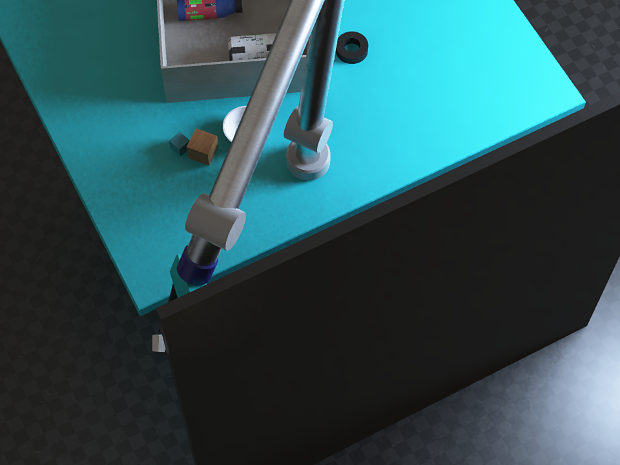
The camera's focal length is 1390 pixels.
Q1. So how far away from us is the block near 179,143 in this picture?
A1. 2.58 metres.

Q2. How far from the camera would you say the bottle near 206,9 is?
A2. 2.7 metres.

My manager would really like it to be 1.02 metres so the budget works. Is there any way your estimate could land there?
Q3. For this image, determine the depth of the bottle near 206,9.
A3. 2.7 metres.

